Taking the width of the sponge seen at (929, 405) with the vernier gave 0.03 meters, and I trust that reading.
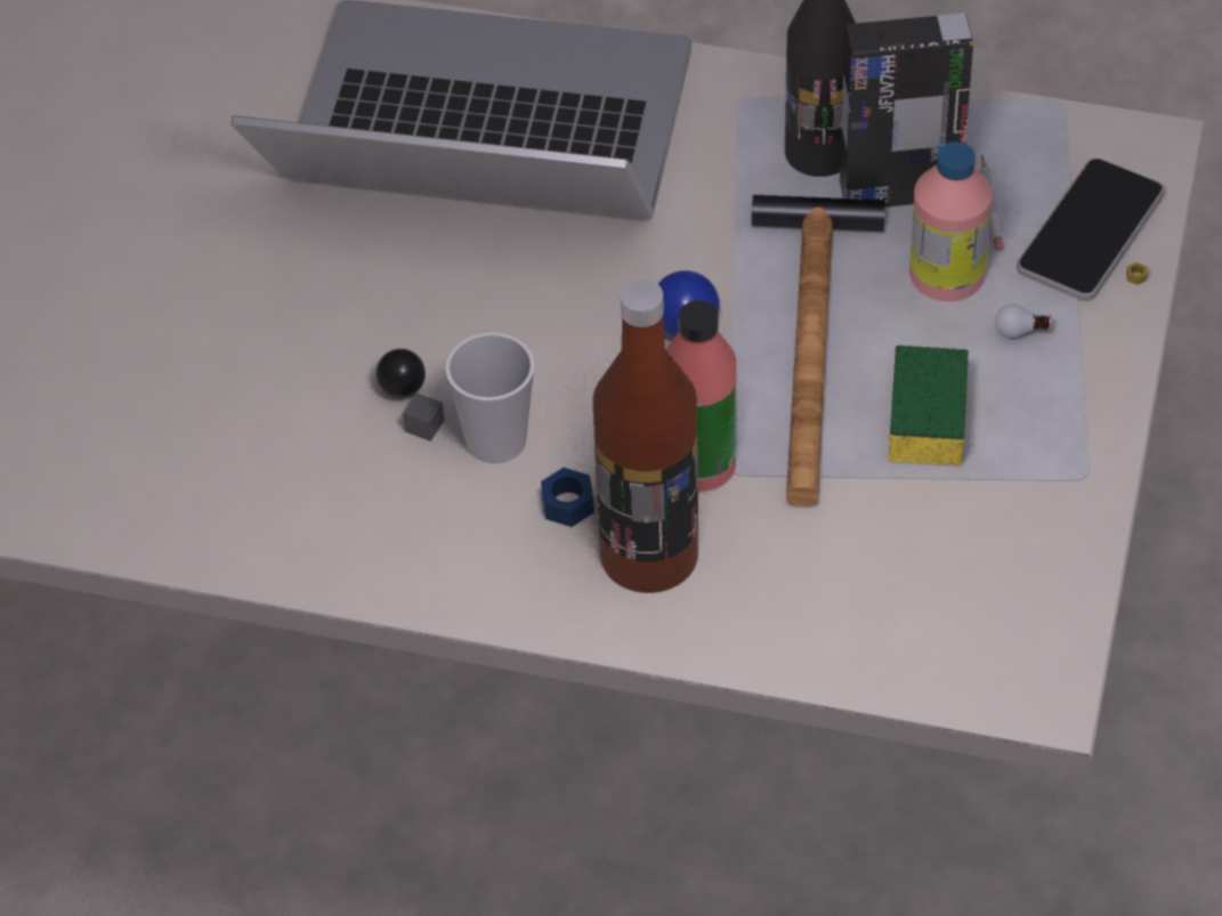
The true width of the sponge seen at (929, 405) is 0.03 meters.
